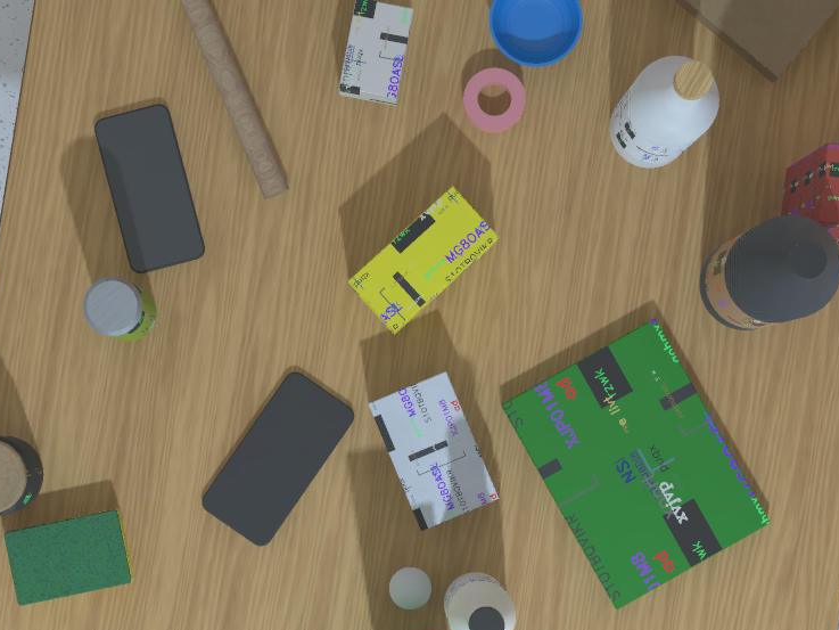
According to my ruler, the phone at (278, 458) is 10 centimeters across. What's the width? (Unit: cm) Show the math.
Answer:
Physical size = 10.0 cm (as stated)
Answer: 10.0 cm
